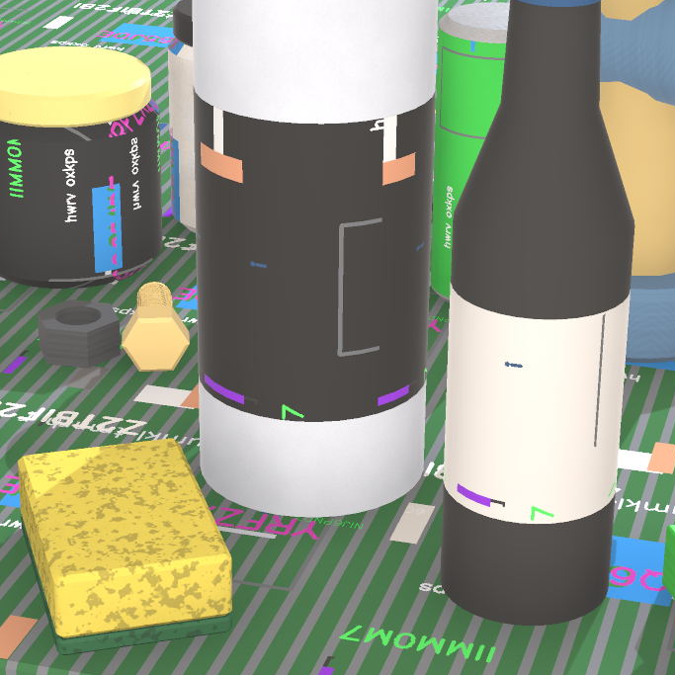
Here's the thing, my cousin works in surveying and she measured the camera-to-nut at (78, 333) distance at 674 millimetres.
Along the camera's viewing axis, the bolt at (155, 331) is 670 millimetres out.
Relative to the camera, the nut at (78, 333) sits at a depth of 674 millimetres.
